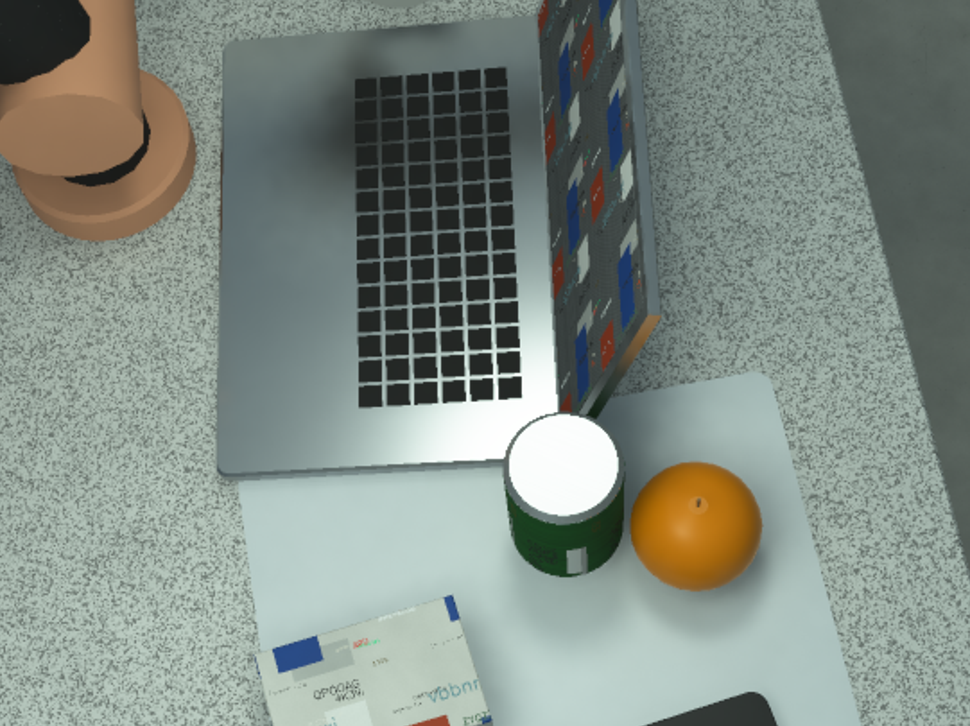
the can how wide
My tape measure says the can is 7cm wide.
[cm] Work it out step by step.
True size ≈ 7.0 cm (your figure)
Answer: 7.0 cm
